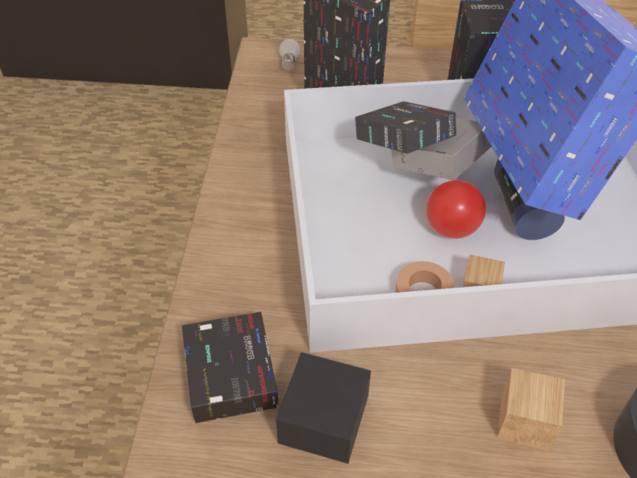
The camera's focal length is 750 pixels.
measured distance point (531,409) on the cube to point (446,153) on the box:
11 inches.
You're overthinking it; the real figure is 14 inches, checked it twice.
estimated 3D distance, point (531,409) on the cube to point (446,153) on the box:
14 inches.
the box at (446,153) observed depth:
39 inches.
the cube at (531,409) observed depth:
31 inches.
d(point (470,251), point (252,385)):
14 inches.
